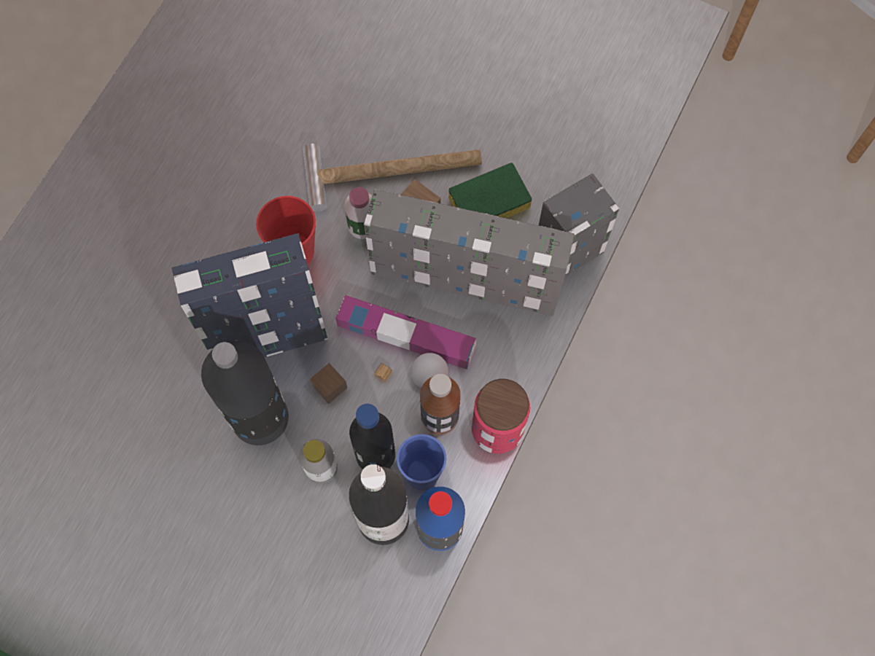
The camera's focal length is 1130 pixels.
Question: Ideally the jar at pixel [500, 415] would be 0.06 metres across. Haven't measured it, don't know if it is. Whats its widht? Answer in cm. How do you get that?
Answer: Depth ≈ 158.0 cm
Edge pixels: (473, 412), (527, 419)
Span in the image = sqrt((527 - 473)^2 + (419 - 412)^2) = 54 px
Actual span = depth * span in the image / focal length = 158.0 * 54 / 1130 = 7.6 cm
